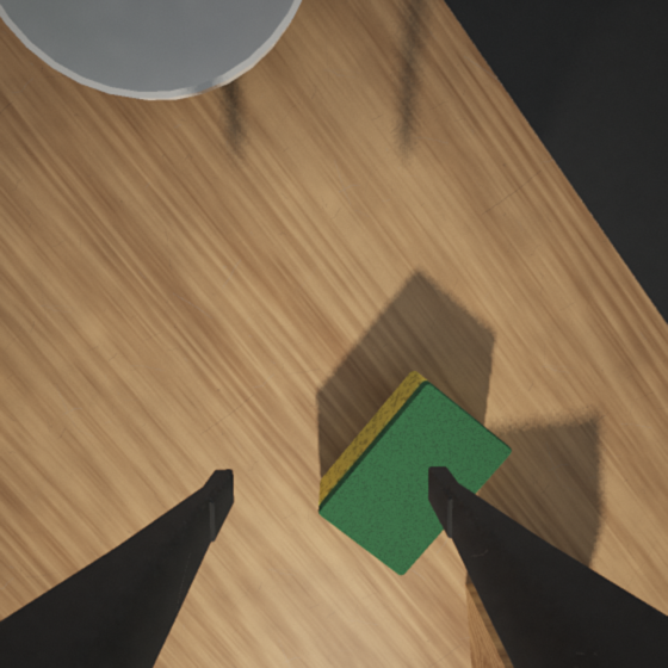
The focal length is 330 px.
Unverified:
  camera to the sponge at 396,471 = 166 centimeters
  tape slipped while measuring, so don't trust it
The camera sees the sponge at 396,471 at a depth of 18 centimeters.
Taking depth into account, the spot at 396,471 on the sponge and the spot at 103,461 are 18 centimeters apart.
